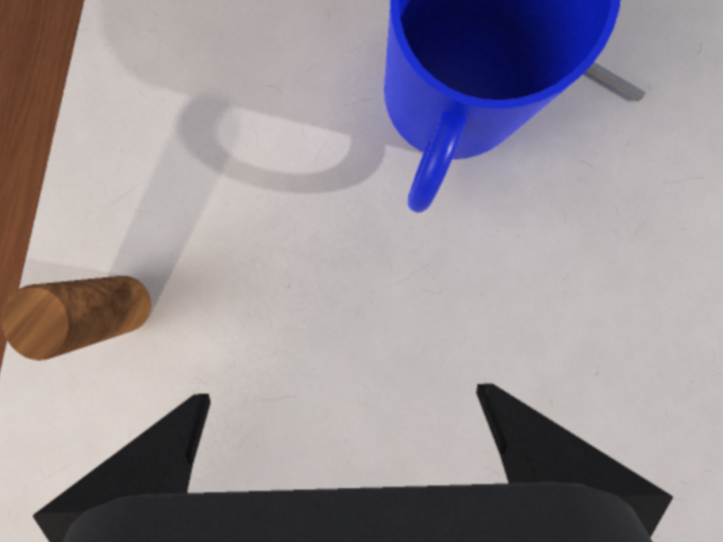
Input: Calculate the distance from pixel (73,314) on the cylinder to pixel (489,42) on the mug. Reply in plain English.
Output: The straight-line distance between pixel (73,314) on the cylinder and pixel (489,42) on the mug is 0.243 metres.
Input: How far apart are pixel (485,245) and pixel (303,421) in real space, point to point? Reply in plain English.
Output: Between pixel (485,245) and pixel (303,421), the distance is 0.142 metres.
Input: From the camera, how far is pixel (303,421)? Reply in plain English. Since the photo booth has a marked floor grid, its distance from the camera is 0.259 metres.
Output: Pixel (303,421) has a depth from the camera of 0.259 metres.
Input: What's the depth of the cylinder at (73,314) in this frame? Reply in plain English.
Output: Seen from the camera, the cylinder at (73,314) lies at a depth of 0.188 metres.
